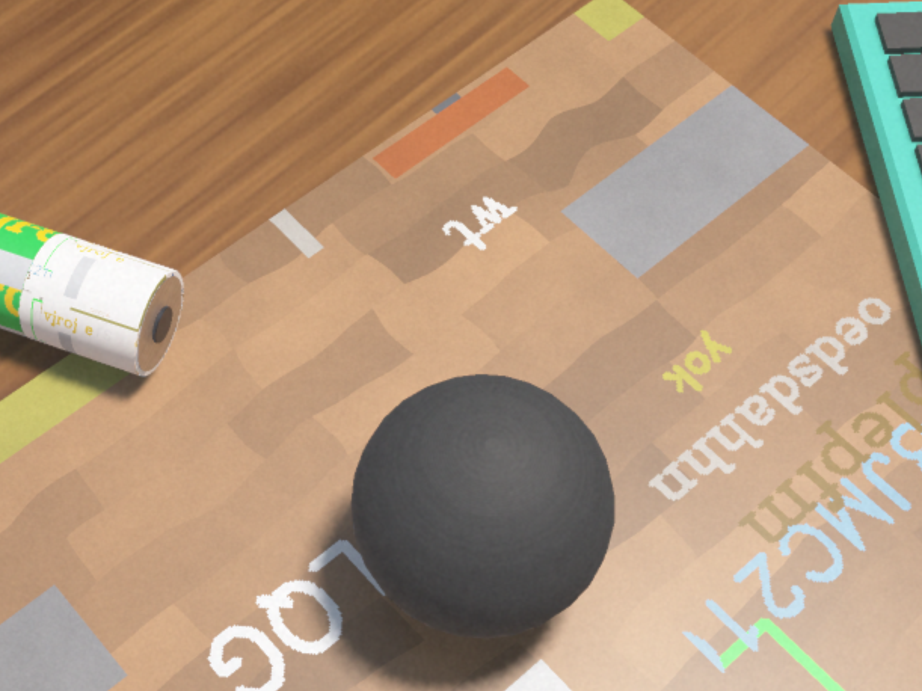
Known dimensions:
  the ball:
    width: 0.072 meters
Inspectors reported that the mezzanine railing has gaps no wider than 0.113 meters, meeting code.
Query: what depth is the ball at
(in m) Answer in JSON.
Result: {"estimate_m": 0.365}
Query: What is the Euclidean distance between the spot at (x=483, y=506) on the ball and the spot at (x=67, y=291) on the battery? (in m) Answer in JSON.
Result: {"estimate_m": 0.159}
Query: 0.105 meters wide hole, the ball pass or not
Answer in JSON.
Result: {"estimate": true}
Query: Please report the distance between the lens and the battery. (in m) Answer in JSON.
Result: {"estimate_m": 0.441}
